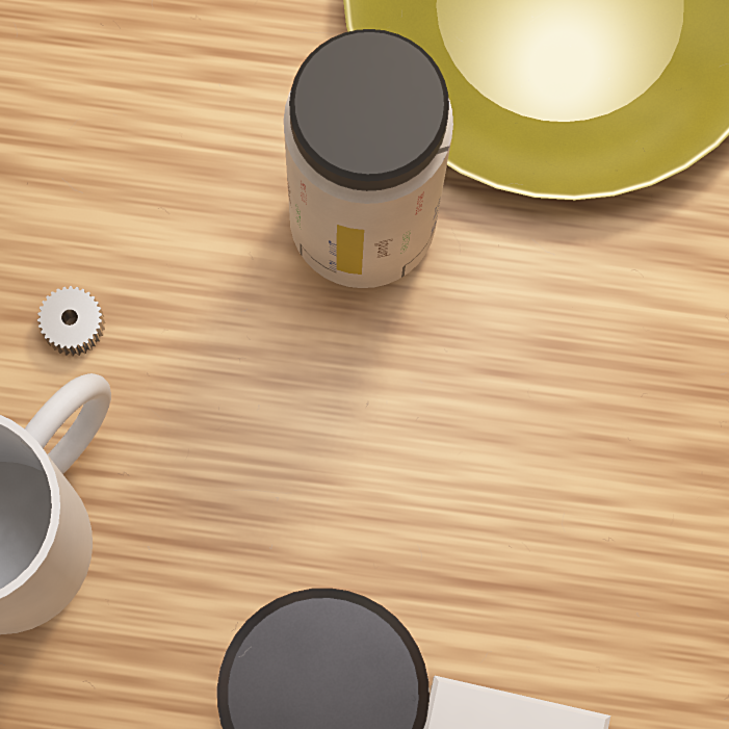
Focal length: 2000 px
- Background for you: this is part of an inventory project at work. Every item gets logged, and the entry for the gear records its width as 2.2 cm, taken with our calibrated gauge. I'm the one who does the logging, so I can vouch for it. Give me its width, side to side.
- 2.2 cm
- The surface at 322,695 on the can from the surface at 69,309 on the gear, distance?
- I get 18.4 cm.
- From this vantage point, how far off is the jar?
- The camera is 59.3 cm from the jar.
